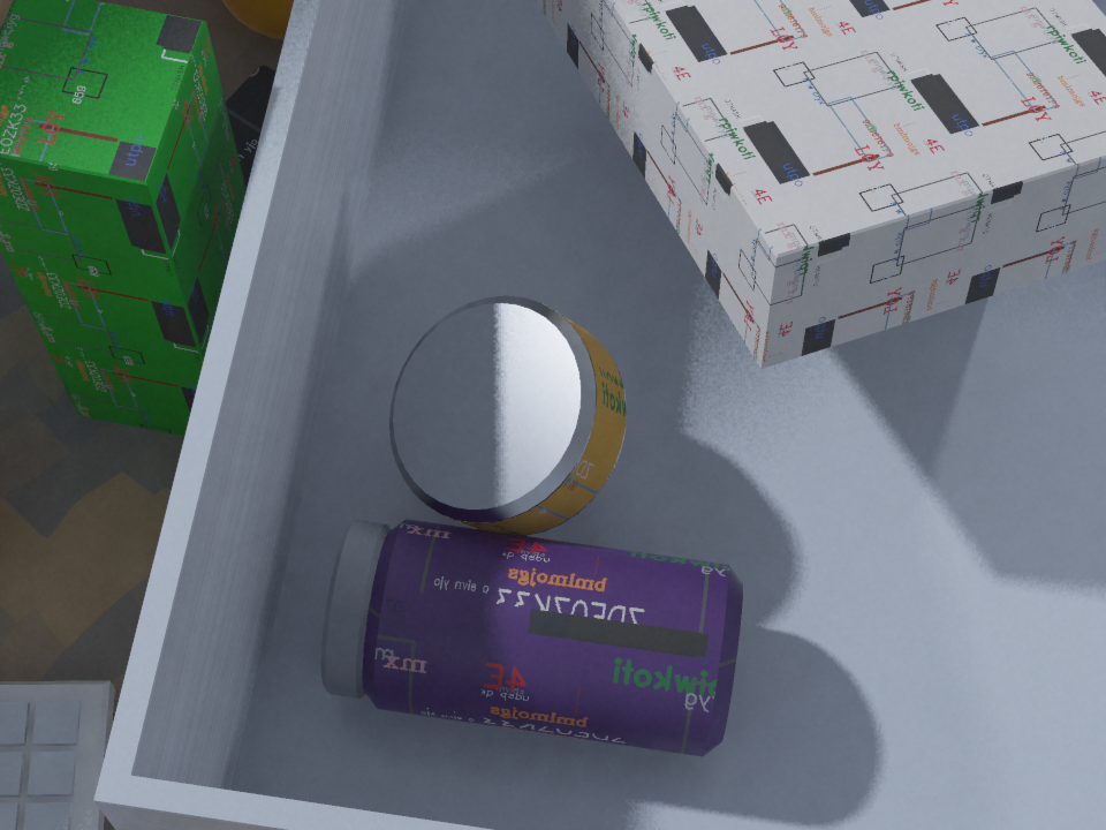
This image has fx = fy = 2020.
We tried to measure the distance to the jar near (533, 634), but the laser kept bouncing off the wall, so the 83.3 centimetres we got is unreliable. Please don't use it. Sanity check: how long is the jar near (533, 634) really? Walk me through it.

Distance from the camera ≈ 70.7 cm
Endpoints: (326, 605), (735, 663)
Size in the image = √((735 − 326)² + (663 − 605)²) = 413 px
Actual size = distance from the camera × size in the image ÷ focal length = 70.7 × 413 ÷ 2020 = 14.5 cm
